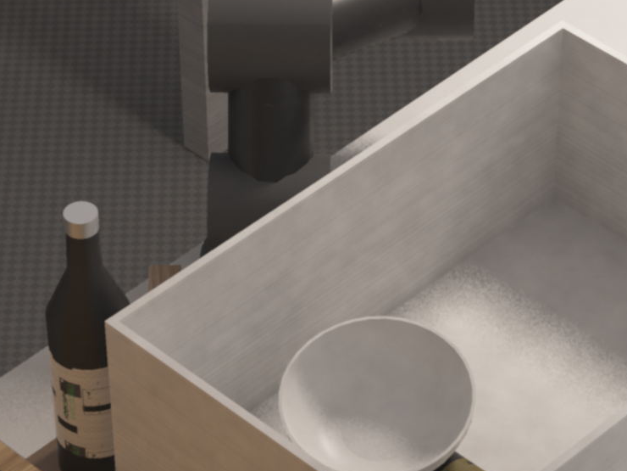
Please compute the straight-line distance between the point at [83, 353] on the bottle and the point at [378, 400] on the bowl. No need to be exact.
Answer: approx. 0.3 metres
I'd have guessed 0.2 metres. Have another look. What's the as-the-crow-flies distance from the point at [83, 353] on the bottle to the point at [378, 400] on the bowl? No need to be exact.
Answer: approx. 0.3 metres
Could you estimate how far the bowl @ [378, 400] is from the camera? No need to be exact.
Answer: approx. 2.8 metres
